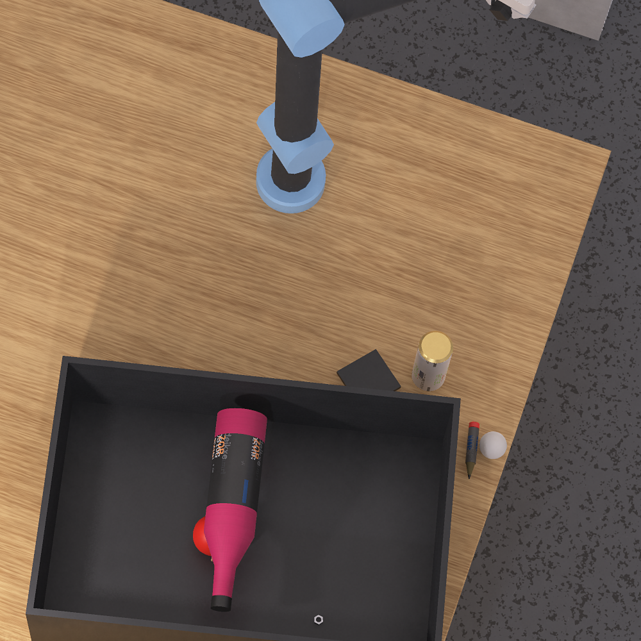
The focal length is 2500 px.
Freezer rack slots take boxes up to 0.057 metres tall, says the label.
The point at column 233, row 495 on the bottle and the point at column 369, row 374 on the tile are 0.4 metres apart.
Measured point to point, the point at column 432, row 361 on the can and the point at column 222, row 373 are 0.3 metres apart.
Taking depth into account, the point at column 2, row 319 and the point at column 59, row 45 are 0.5 metres apart.
